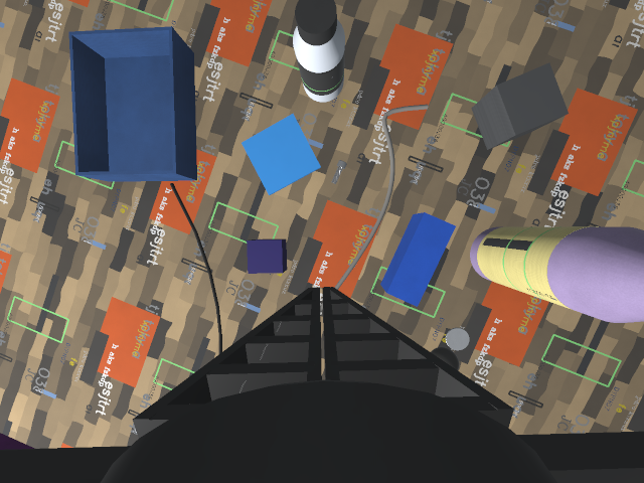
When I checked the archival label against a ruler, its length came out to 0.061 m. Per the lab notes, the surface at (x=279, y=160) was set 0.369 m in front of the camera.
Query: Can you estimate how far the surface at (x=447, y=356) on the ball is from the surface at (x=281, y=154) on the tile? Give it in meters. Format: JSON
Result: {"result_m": 0.334}
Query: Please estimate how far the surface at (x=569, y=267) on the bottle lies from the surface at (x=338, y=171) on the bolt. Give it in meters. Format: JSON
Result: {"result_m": 0.249}
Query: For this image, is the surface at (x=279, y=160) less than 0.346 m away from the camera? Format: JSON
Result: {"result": false}
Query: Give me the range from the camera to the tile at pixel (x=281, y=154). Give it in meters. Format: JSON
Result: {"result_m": 0.368}
